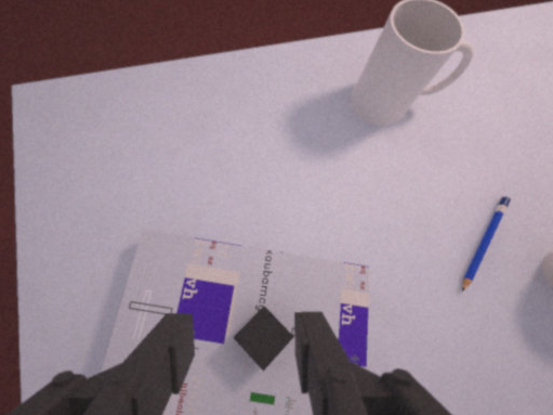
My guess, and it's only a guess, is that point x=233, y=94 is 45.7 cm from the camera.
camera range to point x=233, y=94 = 39.8 cm.
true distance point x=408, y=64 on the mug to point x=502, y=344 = 31.4 cm.
